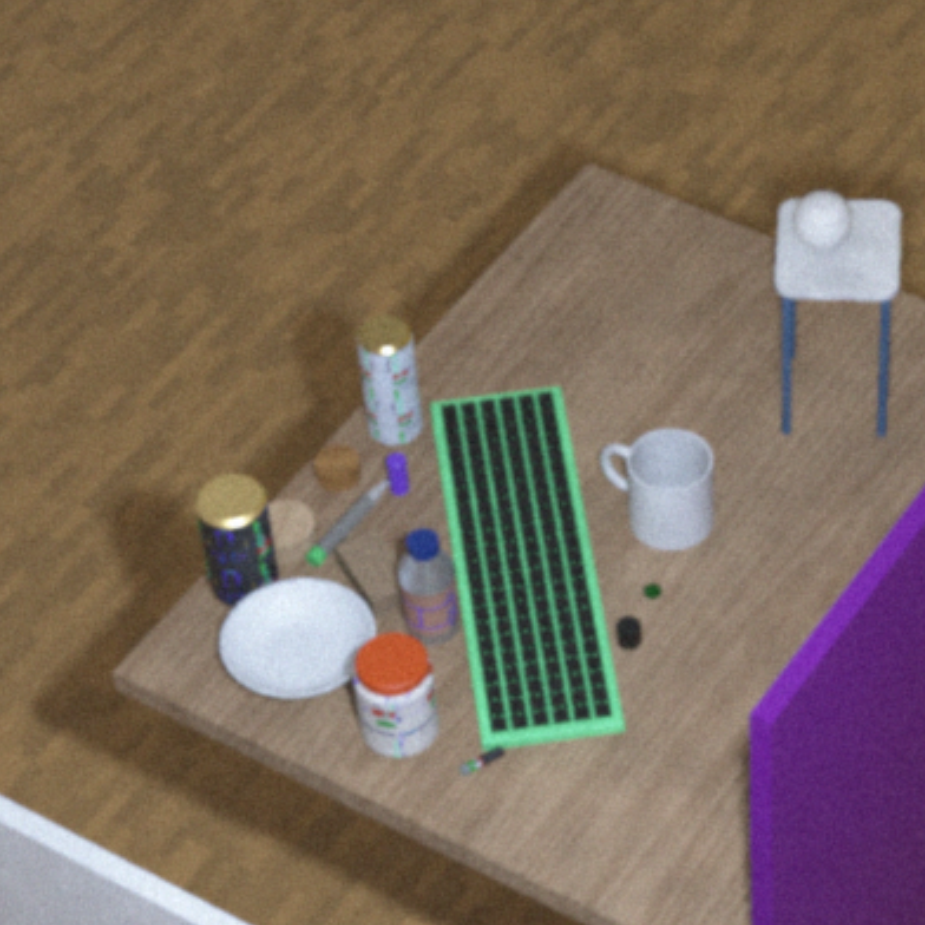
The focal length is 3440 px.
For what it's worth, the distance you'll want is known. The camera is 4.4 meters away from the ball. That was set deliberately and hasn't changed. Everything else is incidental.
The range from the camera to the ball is 4.4 meters.
